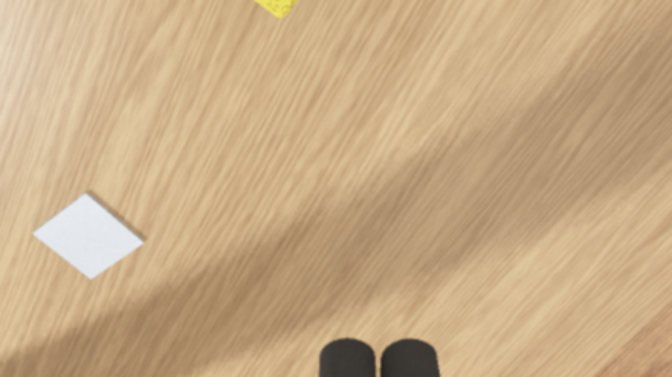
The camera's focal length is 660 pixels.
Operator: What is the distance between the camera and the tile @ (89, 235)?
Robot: About 41.1 centimeters.
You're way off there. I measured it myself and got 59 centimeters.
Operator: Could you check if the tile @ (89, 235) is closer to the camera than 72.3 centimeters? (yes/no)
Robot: Yes.
